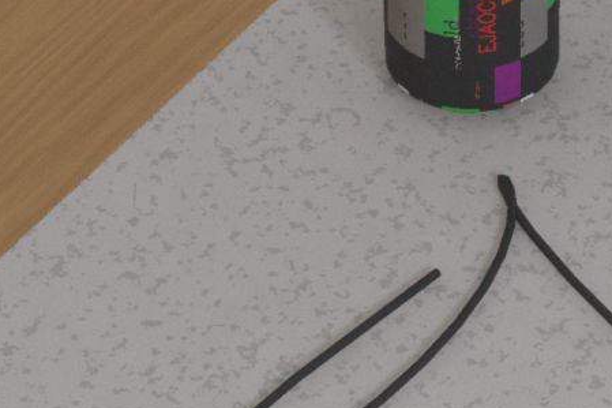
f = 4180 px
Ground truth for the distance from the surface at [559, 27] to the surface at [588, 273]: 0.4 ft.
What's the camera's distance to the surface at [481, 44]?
Approximately 5.5 ft.
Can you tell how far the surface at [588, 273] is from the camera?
Approximately 5.4 ft.
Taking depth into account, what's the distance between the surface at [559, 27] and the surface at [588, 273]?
0.4 ft.
